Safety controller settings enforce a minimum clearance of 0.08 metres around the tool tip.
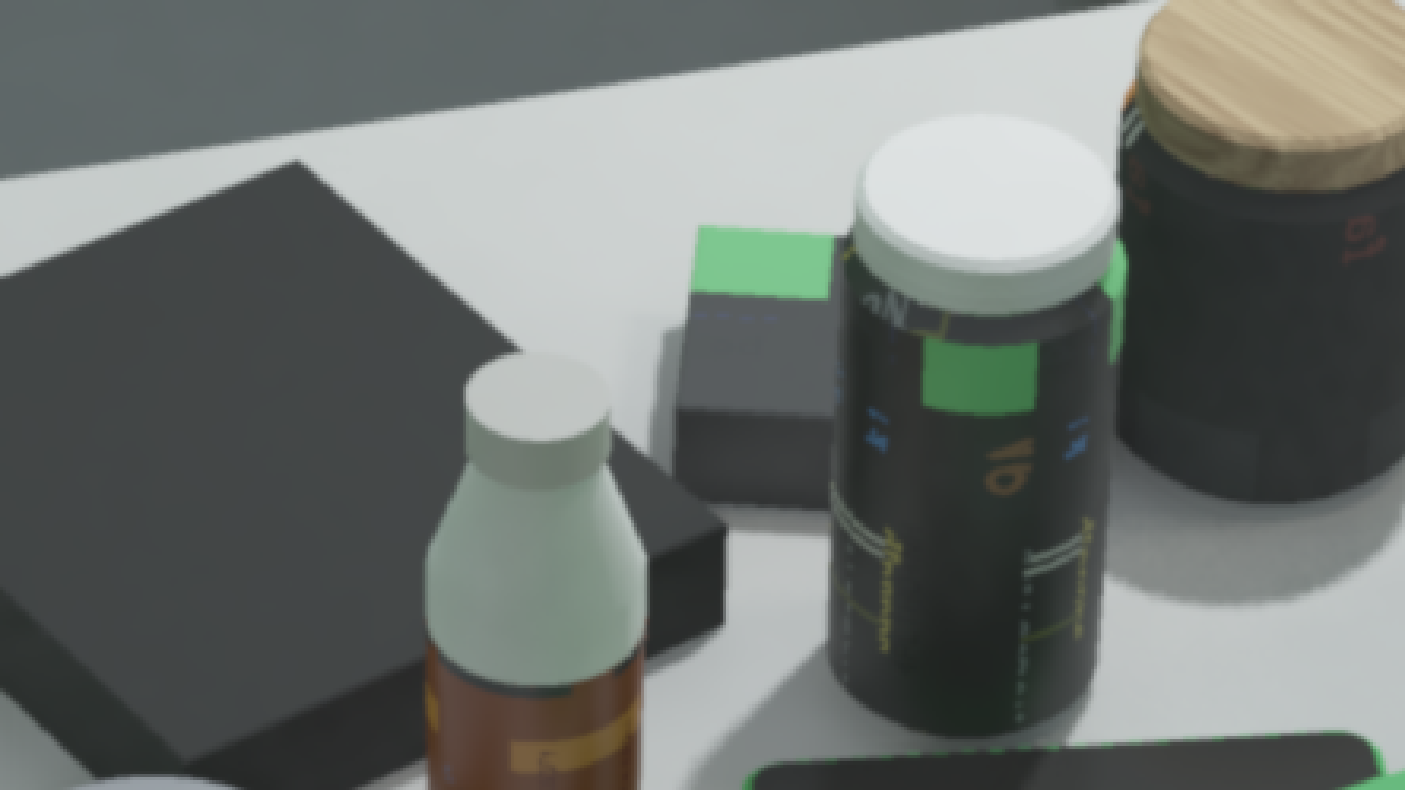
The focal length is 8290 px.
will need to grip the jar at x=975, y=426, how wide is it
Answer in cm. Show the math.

Distance ~ 182.0 cm
Opposite edges: (836, 419), (1111, 434)
Span in the image = sqrt((1111 - 836)**2 + (434 - 419)**2) = 275 px
Actual span = distance * span in the image / focal length = 182.0 * 275 / 8290 = 6.0 cm
